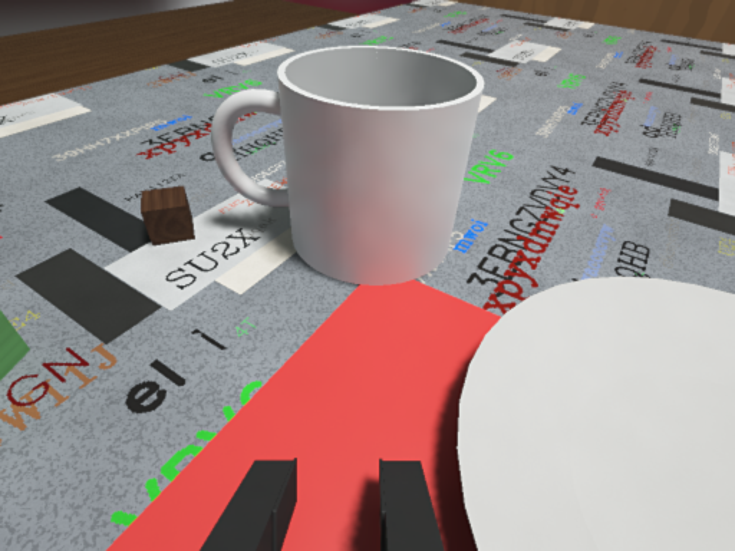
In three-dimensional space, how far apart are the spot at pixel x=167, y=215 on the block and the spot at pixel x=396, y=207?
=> Roughly 124 mm in a straight line.
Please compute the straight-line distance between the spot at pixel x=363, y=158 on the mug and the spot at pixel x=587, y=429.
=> Looks like 132 mm.
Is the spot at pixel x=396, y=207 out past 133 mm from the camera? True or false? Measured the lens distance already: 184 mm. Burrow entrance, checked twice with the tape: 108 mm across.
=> true
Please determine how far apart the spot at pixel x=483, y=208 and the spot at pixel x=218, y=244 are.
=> It comes to 165 mm.
